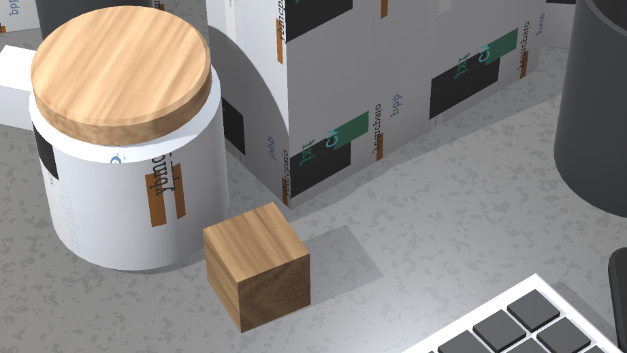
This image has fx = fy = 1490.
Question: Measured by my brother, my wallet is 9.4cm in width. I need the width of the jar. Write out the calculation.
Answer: Distance from the camera: about 64.6 cm
Edges: (37, 145), (223, 130)
Size in pixels = sqrt((223 - 37)^2 + (145 - 130)^2) = 187 px
Real size = distance from the camera * size in pixels / focal length = 64.6 * 187 / 1490 = 8.1 cm
